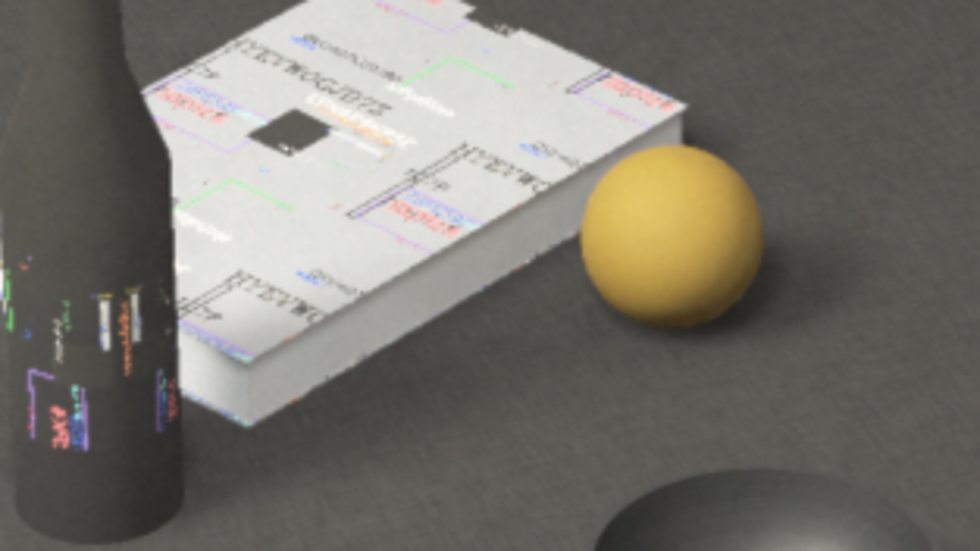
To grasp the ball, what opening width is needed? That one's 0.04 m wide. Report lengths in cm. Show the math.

Actual span = 4.0 cm, as given
So the width is 4.0 cm.
